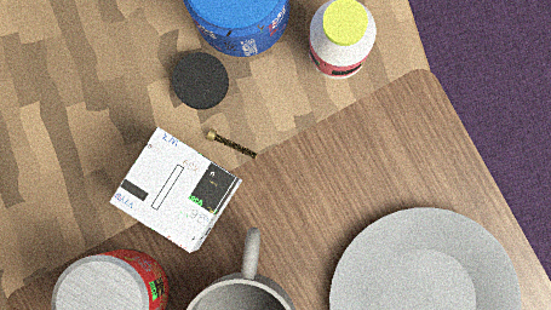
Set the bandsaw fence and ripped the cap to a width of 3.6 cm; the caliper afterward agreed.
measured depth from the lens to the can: 57.5 cm.
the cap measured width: 3.6 cm.
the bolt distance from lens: 66.8 cm.
